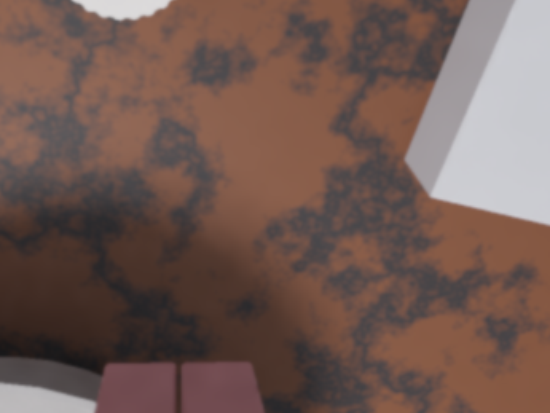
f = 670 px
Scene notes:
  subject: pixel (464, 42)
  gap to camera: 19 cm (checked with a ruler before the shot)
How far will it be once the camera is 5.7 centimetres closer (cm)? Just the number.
13.3
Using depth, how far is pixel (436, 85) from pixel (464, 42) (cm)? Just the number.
1.7
